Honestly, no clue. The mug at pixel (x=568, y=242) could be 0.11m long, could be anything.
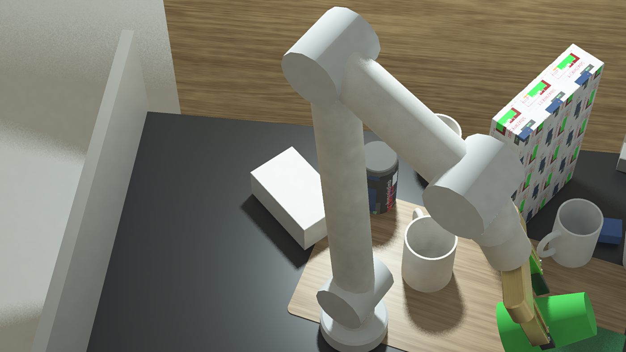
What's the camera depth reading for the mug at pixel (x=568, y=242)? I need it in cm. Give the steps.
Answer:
Real size ≈ 11.0 cm
Opposite edges: (559, 263), (584, 199)
Size in pixels = sqrt((584 - 559)^2 + (263 - 199)^2) = 69 px
Focal length ≈ 1200 px
Depth = focal length * real size / size in pixels = 1200 * 11.0 / 69 = 191.3 cm
